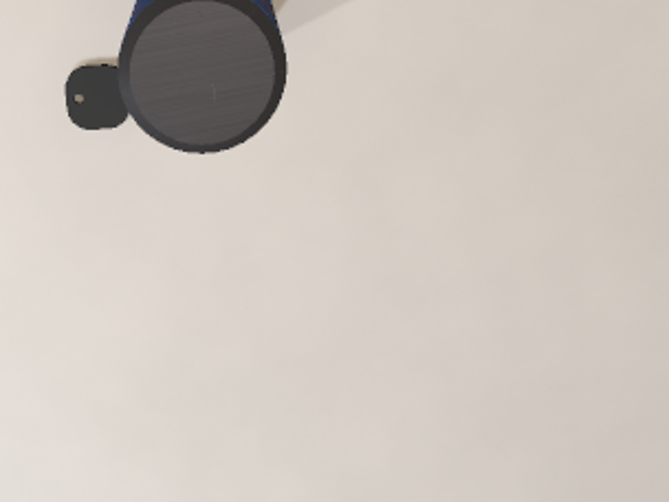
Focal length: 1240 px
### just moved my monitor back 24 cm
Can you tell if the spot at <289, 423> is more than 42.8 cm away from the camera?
yes

